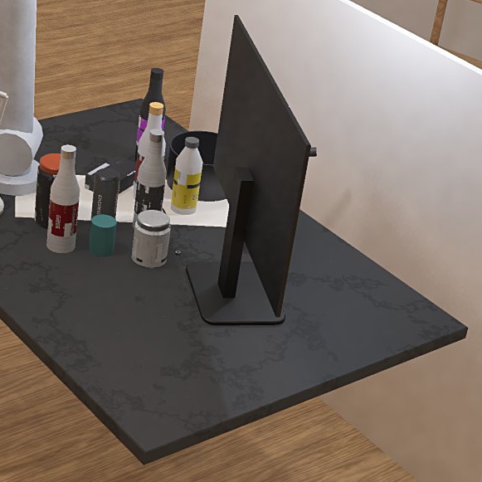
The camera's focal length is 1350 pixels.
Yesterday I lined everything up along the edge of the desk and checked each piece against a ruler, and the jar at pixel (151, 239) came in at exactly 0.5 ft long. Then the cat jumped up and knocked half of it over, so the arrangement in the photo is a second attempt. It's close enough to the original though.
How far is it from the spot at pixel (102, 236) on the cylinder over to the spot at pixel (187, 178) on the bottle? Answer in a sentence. I get 1.1 ft.
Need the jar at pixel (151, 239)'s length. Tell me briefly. 0.5 ft end to end.
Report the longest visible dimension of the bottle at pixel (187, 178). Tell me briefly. 0.8 ft.
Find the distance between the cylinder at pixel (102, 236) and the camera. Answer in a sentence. It's 11.7 ft away.
